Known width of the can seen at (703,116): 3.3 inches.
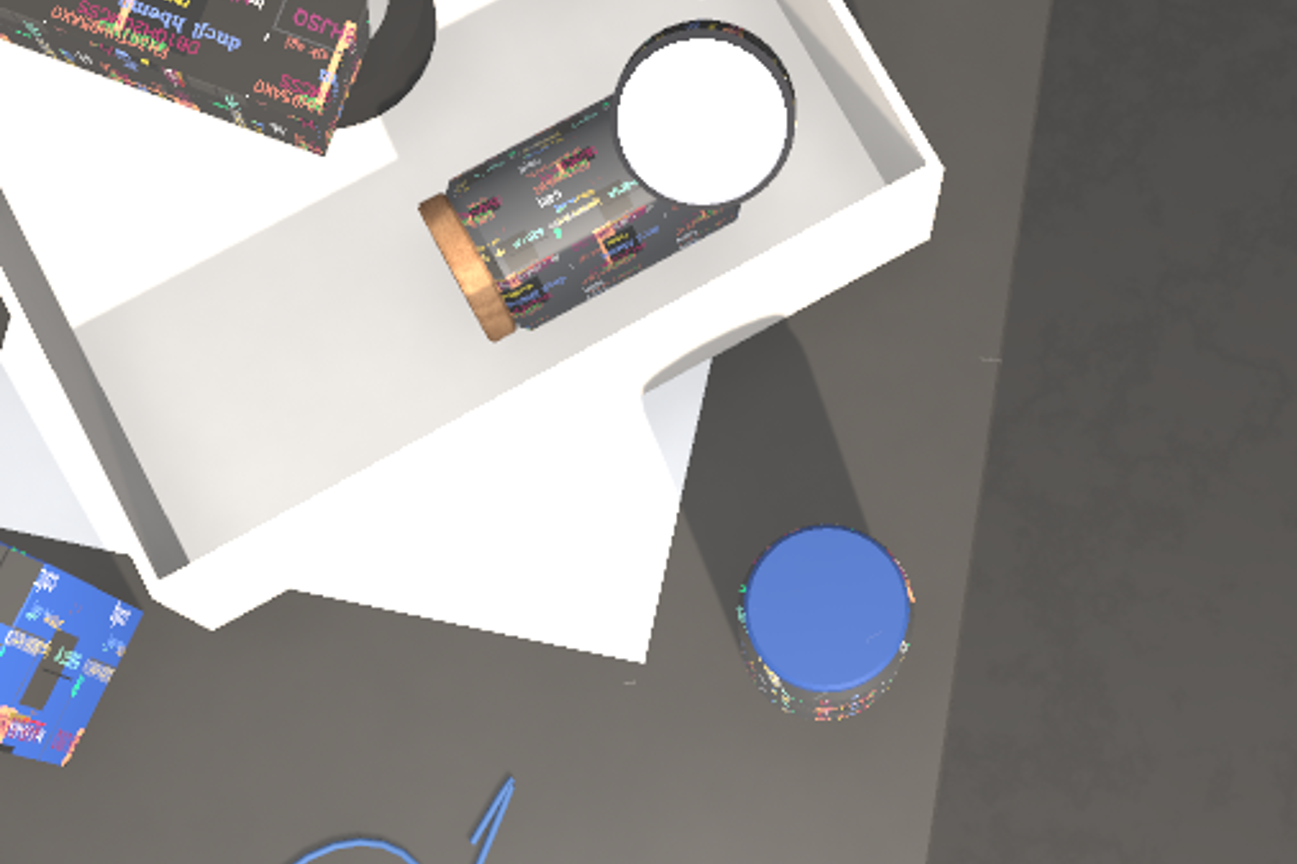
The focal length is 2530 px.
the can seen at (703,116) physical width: 3.3 inches
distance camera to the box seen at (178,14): 44.7 inches
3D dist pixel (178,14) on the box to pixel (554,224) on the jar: 7.7 inches
